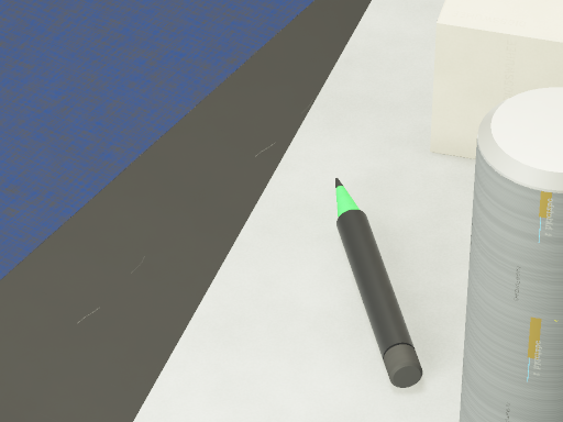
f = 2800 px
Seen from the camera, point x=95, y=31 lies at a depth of 3.2 metres.
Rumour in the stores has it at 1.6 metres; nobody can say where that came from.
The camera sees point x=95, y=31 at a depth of 3.2 metres.
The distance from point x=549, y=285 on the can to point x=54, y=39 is 2.34 metres.
